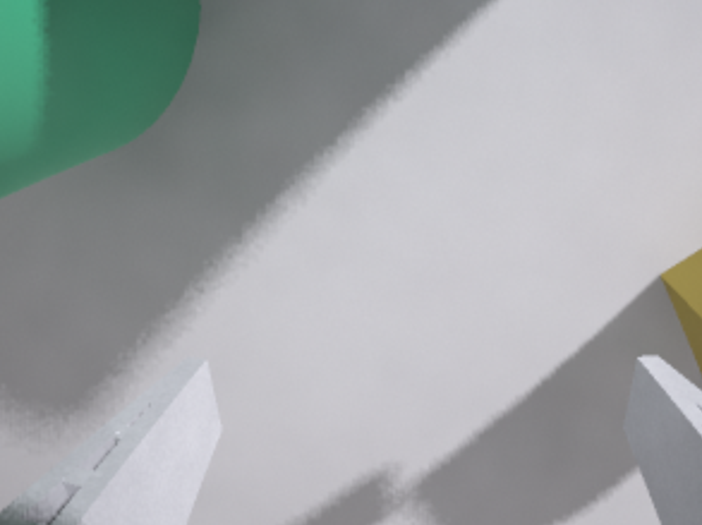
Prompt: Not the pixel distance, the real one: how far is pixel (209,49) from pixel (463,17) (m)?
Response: 0.055

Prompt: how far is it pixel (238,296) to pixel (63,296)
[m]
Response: 0.052

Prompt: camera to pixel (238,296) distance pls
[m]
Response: 0.136

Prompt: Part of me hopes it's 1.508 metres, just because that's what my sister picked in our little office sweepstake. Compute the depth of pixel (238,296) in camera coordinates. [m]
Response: 0.136

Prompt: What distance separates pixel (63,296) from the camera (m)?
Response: 0.143

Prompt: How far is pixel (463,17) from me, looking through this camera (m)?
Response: 0.107

